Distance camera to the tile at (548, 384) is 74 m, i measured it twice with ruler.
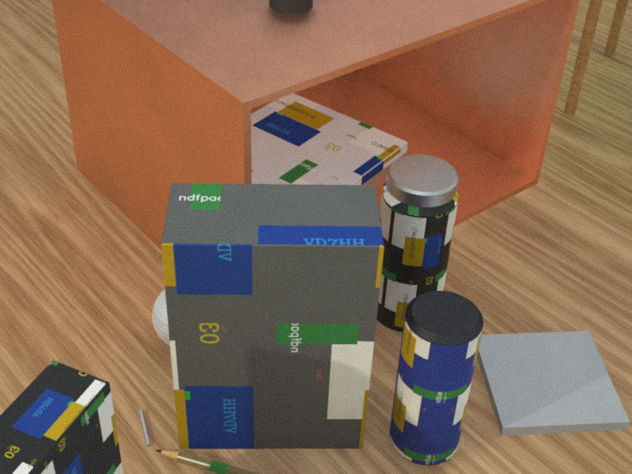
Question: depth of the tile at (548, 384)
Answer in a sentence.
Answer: It looks closer to 74 cm, so I'd double-check that 74 m.

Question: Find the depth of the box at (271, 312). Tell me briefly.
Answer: Somewhere near 60 cm.

